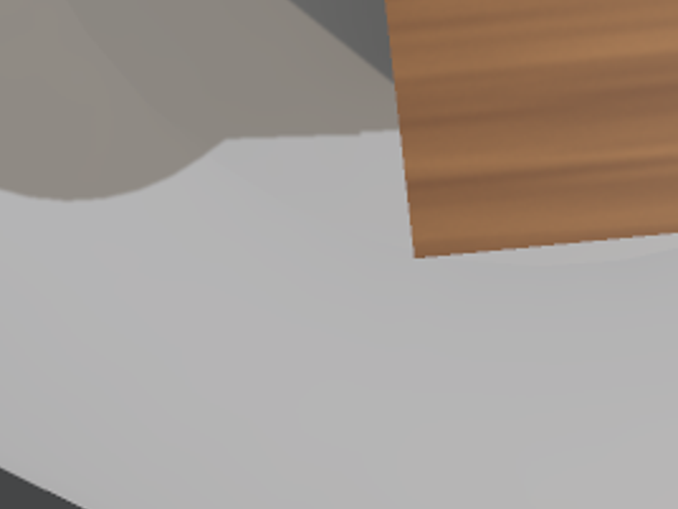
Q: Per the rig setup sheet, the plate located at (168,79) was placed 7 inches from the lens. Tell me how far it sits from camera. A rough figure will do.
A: 7 inches
